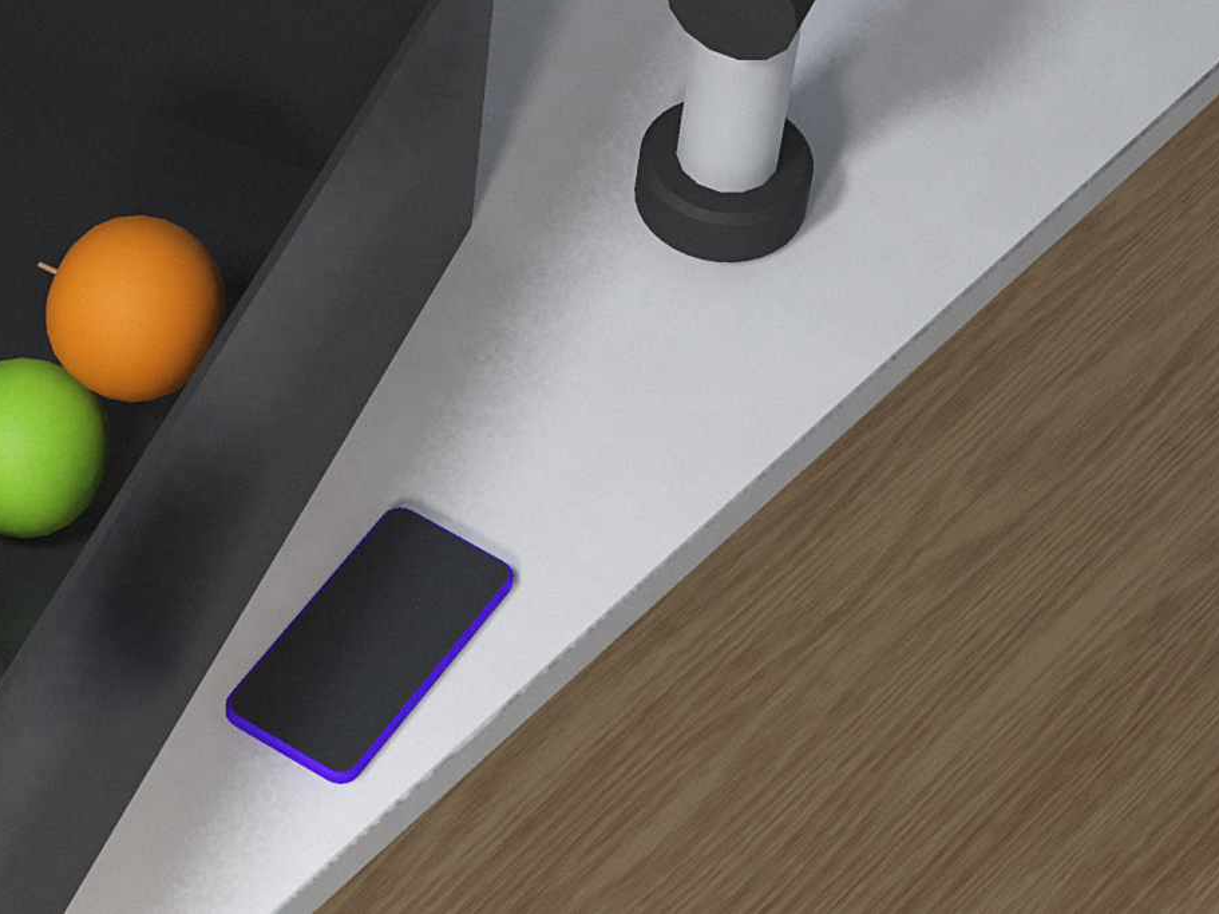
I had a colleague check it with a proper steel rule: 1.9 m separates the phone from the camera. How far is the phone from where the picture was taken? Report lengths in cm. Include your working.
Depth = 190.0 cm (given)
Answer: 190.0 cm
